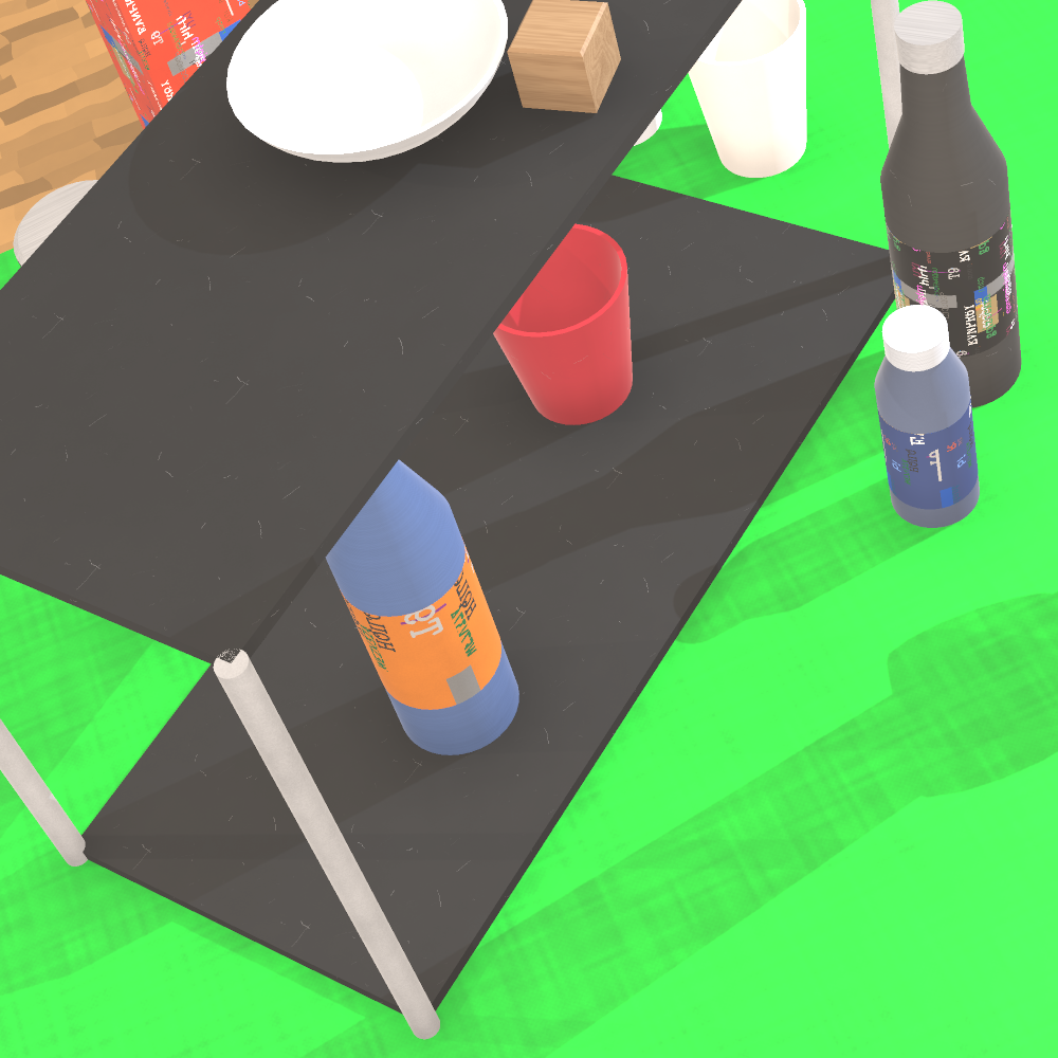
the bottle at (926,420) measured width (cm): 4.4
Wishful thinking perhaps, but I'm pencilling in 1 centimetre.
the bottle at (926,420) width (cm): 4.4
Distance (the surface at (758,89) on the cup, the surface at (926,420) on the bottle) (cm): 26.8
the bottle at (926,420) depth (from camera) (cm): 110.5
